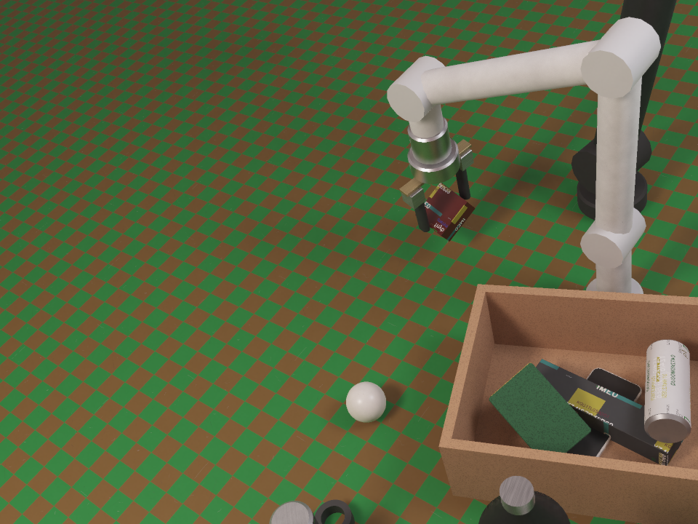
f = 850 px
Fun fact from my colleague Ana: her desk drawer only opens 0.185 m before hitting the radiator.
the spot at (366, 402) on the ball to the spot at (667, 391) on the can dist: 0.391 m.
